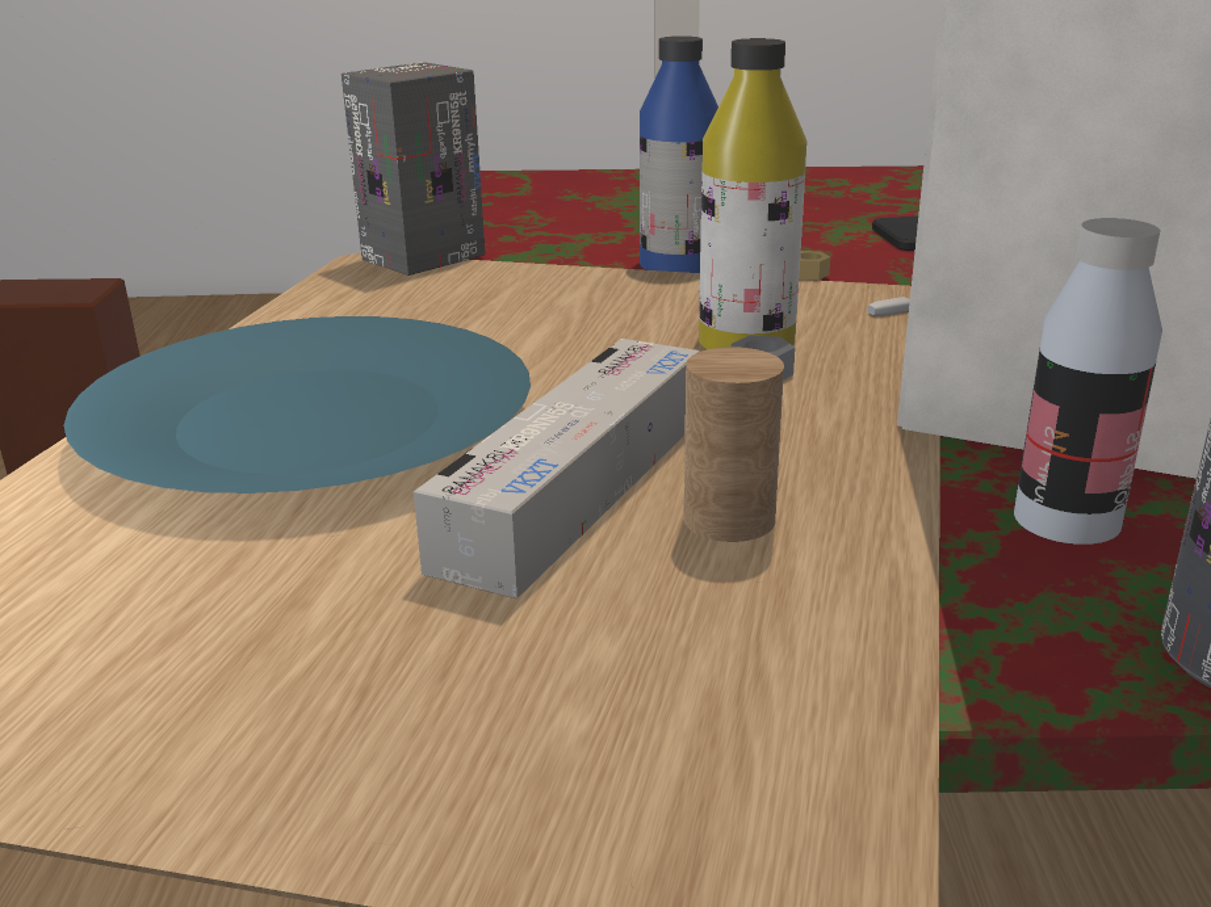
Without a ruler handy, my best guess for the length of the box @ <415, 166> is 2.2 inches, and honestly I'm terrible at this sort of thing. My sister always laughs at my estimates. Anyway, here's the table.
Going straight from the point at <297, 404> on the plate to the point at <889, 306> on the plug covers 15 inches.
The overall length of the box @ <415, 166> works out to 5.5 inches.
